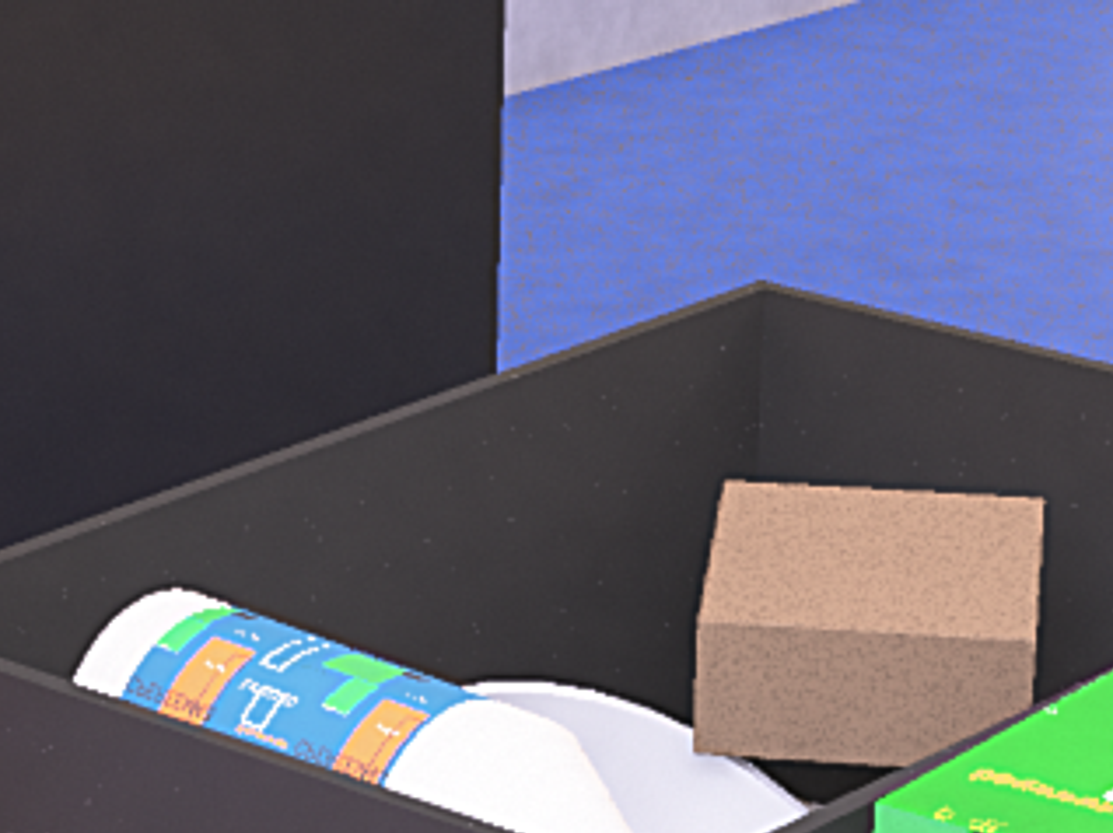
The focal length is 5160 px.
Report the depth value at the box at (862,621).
Somewhere near 1.32 metres.

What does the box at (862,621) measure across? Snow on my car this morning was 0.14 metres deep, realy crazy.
roughly 0.08 metres

